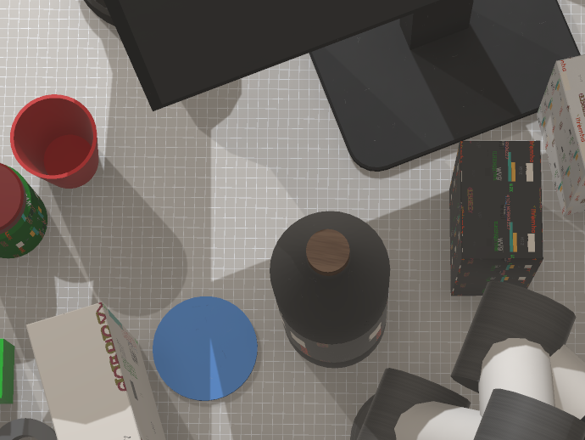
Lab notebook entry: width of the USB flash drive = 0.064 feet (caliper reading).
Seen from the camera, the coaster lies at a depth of 5.1 feet.
